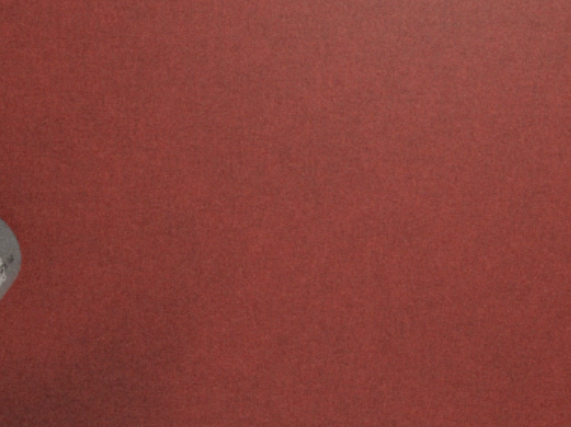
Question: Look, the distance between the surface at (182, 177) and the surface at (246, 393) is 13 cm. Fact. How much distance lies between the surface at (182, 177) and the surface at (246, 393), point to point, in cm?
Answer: 13 cm.

